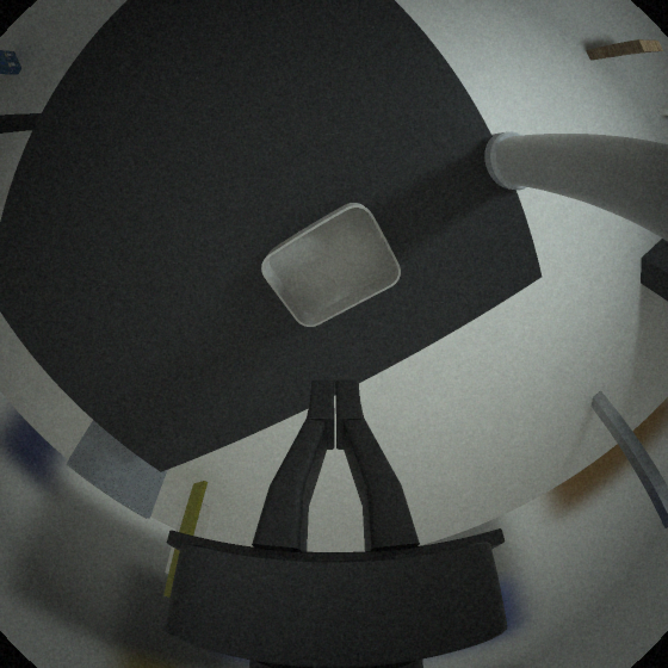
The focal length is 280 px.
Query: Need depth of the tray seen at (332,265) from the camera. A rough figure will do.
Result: 39 cm
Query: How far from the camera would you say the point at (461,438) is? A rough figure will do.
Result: 175 cm
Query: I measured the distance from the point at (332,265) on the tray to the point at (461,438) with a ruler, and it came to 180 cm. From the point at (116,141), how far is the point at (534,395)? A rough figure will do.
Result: 225 cm
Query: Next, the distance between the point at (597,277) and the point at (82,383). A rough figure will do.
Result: 230 cm
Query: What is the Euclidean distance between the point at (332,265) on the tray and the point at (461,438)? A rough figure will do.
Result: 180 cm
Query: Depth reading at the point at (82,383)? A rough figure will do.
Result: 52 cm
